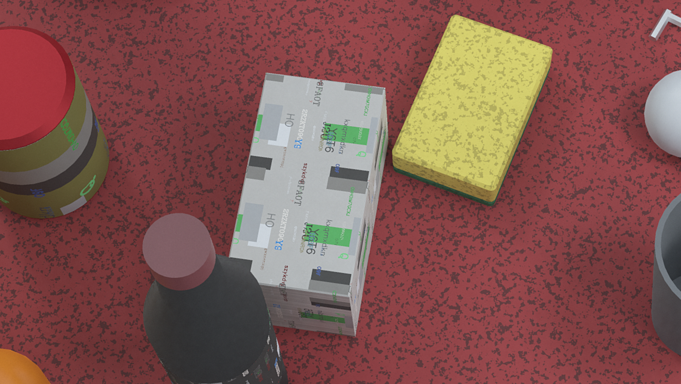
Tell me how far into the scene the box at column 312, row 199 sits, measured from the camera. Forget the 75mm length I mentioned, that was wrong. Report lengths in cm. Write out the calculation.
True size ≈ 14.1 cm
Endpoints: (286, 327), (328, 80)
Apparent size = √((328 - 286)² + (327 - 80)²) = 251 px
Focal length ≈ 1660 px
Distance from the camera = focal length × true size / apparent size = 1660 × 14.1 / 251 = 93.3 cm
